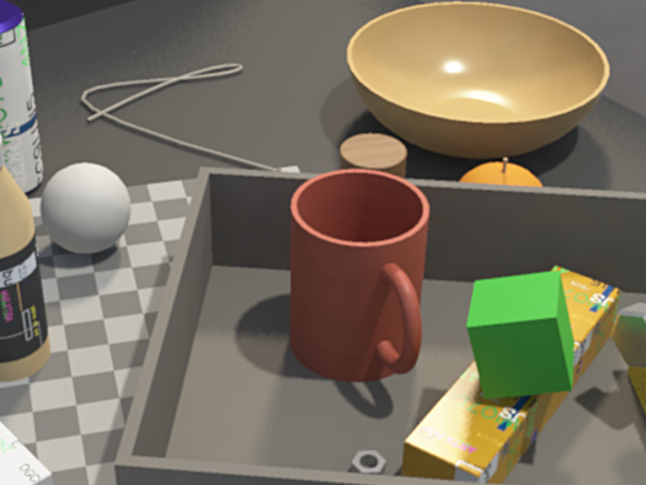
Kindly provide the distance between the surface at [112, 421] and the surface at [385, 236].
0.196m
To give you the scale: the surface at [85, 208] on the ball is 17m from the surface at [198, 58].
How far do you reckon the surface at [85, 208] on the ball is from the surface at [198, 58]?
I think there's been a mix-up: it looks like 0.31m, not 17m.
